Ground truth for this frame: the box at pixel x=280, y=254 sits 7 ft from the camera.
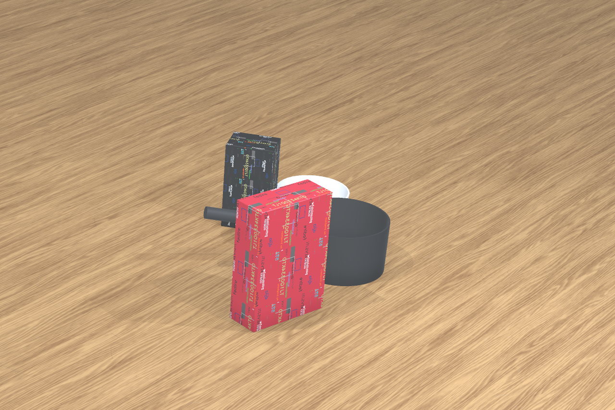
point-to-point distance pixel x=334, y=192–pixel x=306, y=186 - 1 ft
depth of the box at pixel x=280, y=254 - 7 ft
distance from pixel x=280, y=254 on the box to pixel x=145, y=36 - 4 ft
